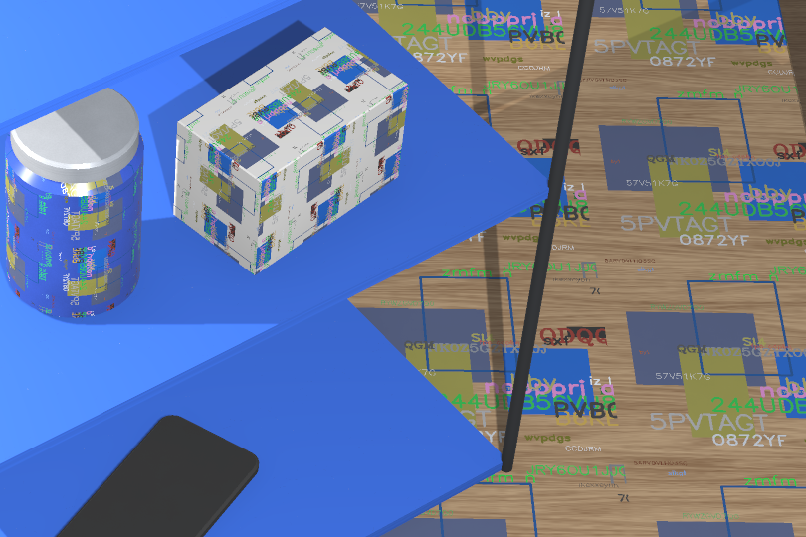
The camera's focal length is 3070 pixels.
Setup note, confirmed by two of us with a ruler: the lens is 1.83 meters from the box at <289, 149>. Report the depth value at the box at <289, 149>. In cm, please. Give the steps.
Depth ≈ 183.0 cm (as stated)
No estimate is needed, so the answer is 183.0 cm.
